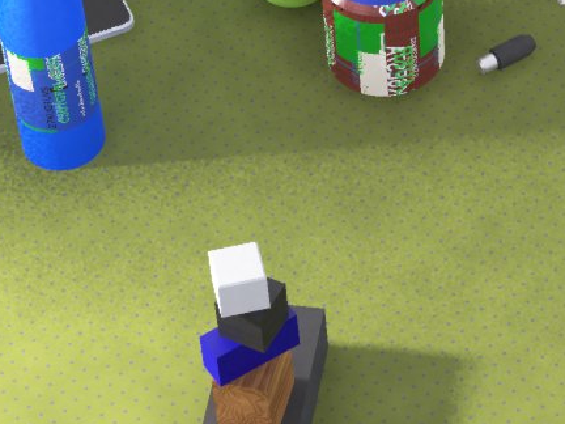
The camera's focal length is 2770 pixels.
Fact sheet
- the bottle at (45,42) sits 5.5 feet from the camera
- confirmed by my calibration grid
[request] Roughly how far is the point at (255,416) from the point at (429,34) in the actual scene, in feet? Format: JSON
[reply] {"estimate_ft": 1.1}
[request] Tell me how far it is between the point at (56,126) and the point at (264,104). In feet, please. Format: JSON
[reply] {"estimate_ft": 0.5}
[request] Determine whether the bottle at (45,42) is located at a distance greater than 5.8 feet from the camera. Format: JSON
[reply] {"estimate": false}
